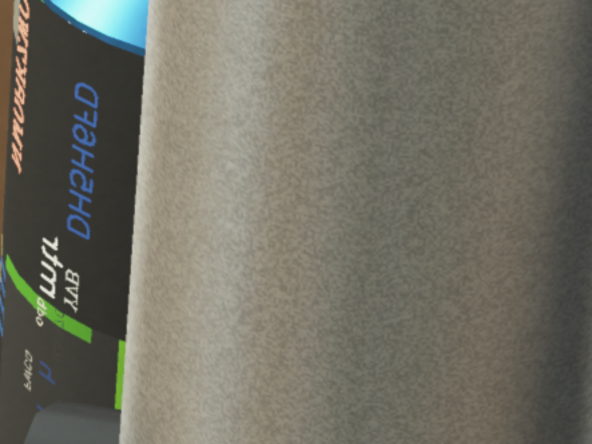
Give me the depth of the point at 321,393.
about 56.2 centimetres
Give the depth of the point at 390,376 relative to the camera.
about 56 centimetres
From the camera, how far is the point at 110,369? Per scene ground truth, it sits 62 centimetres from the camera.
62 centimetres
